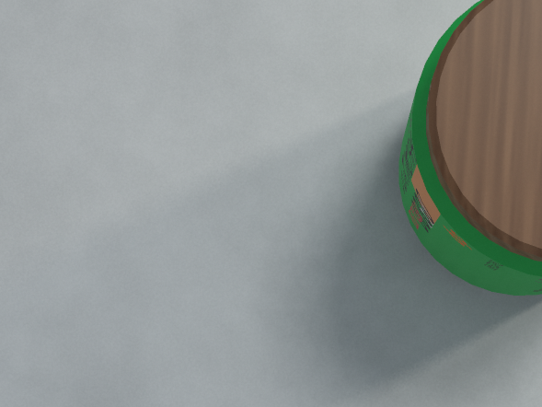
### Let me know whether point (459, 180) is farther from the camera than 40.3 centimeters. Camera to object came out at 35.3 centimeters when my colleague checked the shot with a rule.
No.

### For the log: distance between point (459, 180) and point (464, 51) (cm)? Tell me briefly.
3.5 centimeters

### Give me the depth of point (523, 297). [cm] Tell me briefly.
46.6 centimeters.

